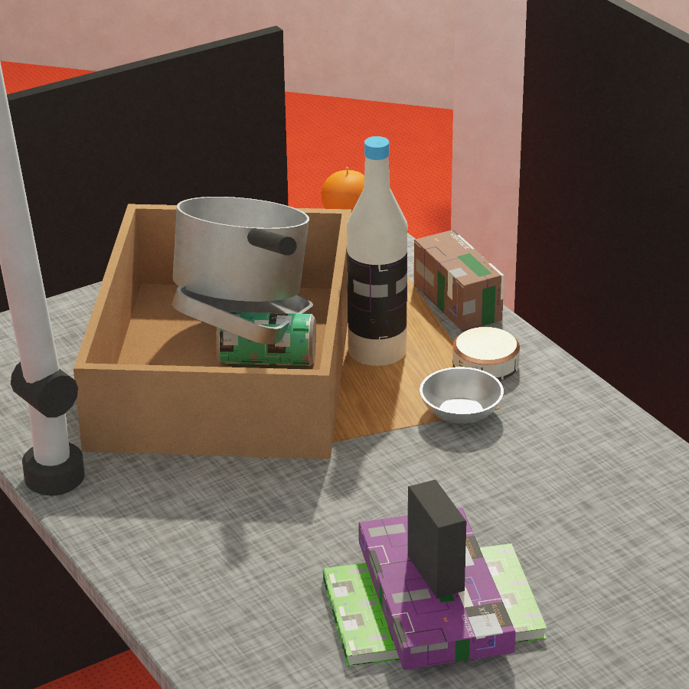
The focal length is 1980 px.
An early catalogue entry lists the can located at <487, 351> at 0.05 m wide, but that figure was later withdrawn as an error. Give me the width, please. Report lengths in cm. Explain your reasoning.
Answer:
Distance from the camera ~ 250.4 cm
Edge pixels: (453, 341), (518, 360)
Apparent size = sqrt((518 - 453)**2 + (360 - 341)**2) = 68 px
Actual size = distance from the camera * apparent size / focal length = 250.4 * 68 / 1980 = 8.6 cm
